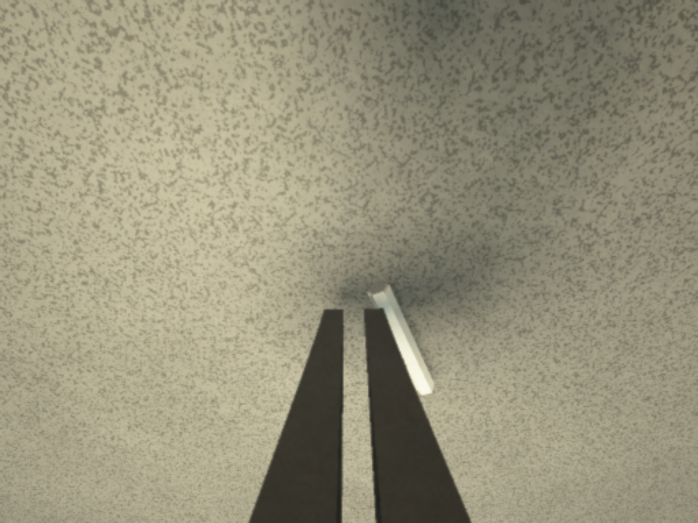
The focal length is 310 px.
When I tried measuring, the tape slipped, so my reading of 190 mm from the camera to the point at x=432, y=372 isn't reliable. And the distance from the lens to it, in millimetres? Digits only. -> 143
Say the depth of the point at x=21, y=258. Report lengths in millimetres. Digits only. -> 109
